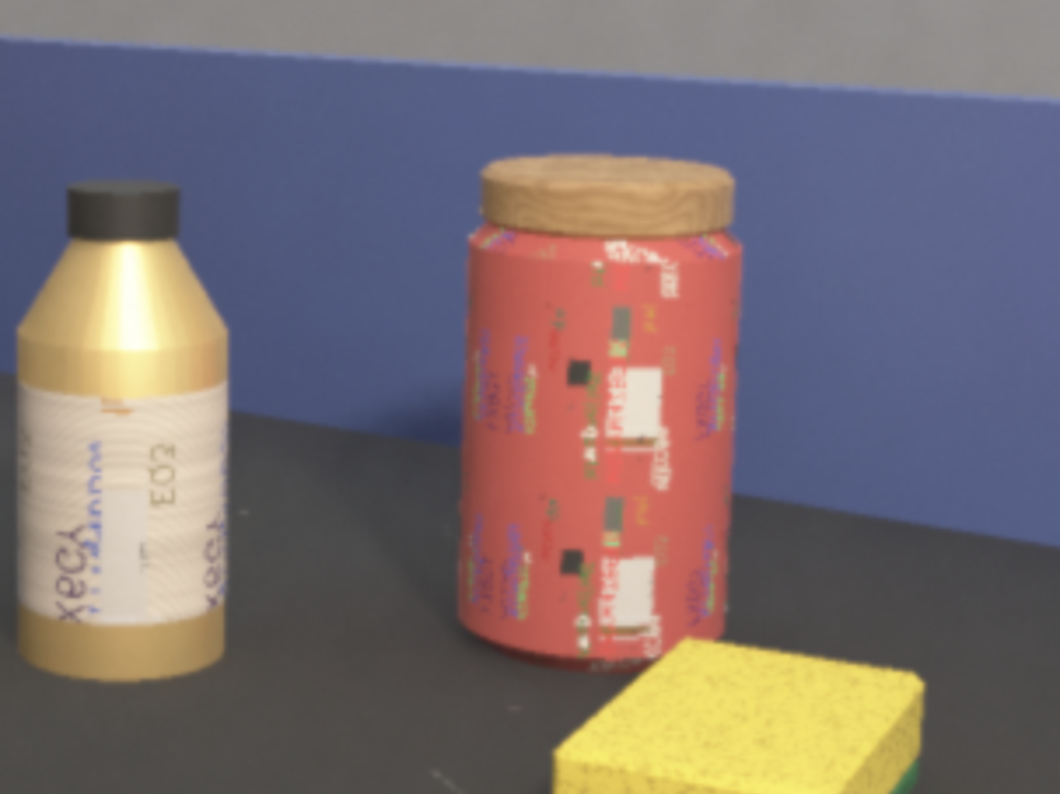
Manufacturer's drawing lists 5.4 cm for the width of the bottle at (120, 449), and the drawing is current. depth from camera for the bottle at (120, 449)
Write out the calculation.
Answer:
True size ~ 5.4 cm, as given
Opposite edges: (19, 428), (225, 428)
Size in the image = 225 - 19 = 206 px
Focal length ~ 2450 px
Depth = focal length * true size / size in the image = 2450 * 5.4 / 206 = 64.2 cm
